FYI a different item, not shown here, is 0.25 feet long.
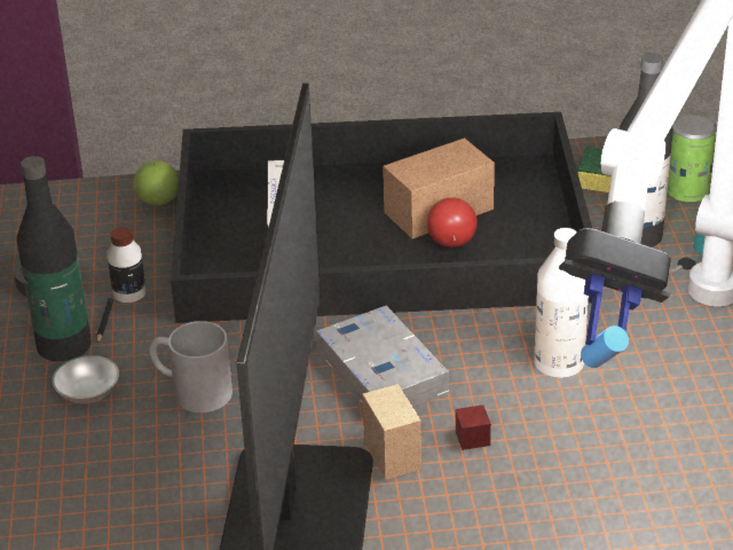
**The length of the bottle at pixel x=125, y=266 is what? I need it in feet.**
Around 0.4 feet, longest side.

